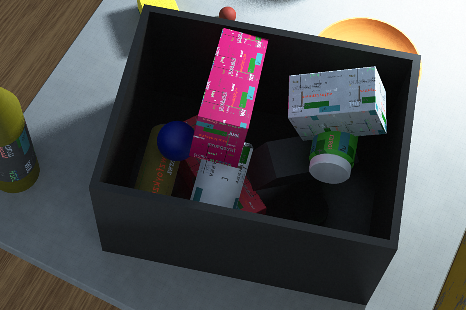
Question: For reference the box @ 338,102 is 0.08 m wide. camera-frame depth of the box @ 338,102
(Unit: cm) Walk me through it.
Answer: Real span = 8.0 cm (your figure)
Opposite edges: (334, 70), (339, 131)
Span in the image = √((339 − 334)² + (131 − 70)²) = 61 px
Focal length ≈ 910 px
Depth = focal length × real span / span in the image = 910 × 8.0 / 61 = 119.3 cm
